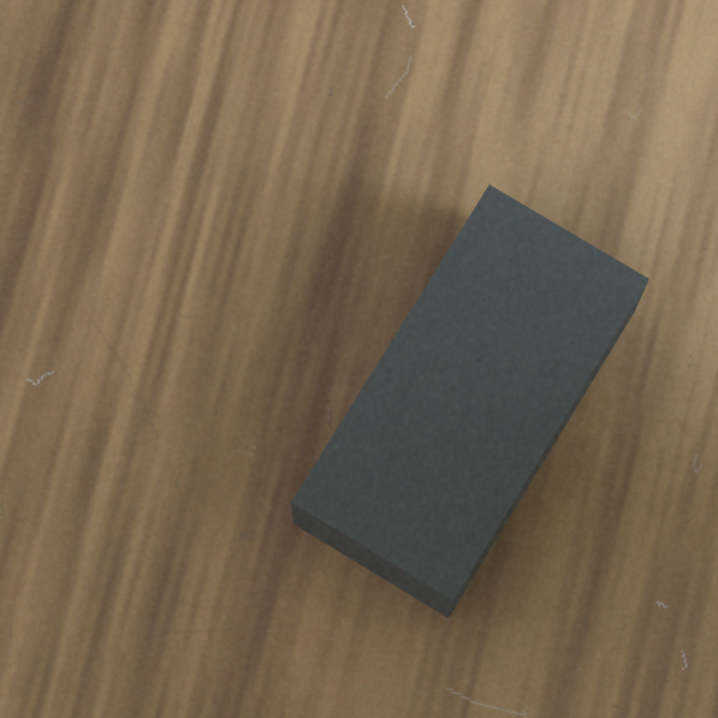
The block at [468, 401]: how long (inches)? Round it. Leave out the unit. 4
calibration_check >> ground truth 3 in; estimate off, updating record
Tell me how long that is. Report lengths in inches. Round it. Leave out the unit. 3
